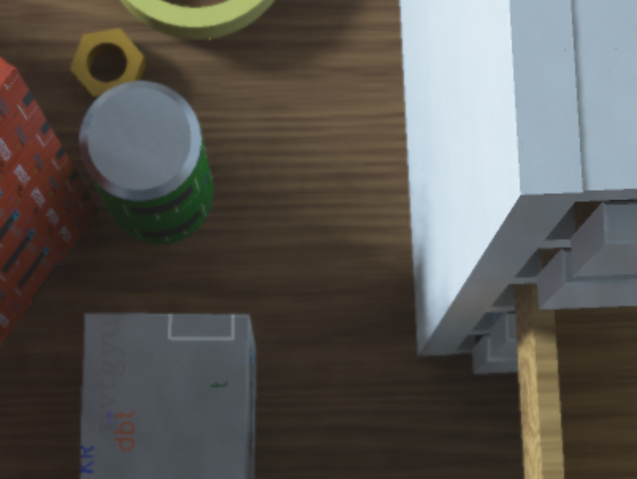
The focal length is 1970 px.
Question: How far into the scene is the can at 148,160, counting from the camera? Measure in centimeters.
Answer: 85.4 cm.

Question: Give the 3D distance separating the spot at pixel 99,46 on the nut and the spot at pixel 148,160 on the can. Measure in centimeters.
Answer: 15.1 cm.

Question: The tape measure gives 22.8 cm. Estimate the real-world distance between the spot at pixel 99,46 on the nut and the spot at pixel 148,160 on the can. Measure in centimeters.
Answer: 22.8 cm.

